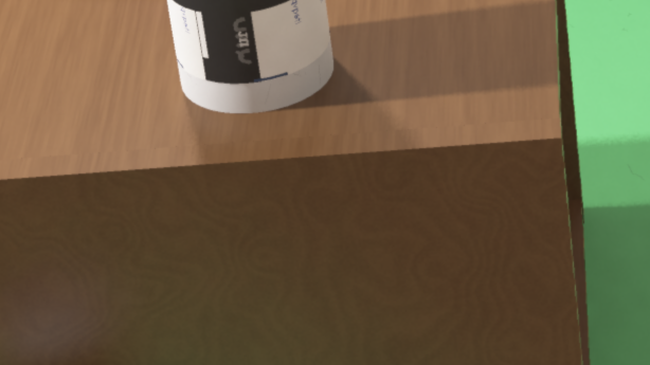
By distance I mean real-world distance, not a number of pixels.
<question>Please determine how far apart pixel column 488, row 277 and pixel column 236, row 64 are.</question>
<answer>around 14 centimeters</answer>
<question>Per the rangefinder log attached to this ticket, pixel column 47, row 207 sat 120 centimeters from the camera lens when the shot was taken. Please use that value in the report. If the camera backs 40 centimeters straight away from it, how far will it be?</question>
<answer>160 centimeters</answer>
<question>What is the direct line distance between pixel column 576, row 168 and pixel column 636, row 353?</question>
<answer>around 12 centimeters</answer>
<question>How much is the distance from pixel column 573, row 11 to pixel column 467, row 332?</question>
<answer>around 53 centimeters</answer>
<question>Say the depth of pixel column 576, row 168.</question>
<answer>around 151 centimeters</answer>
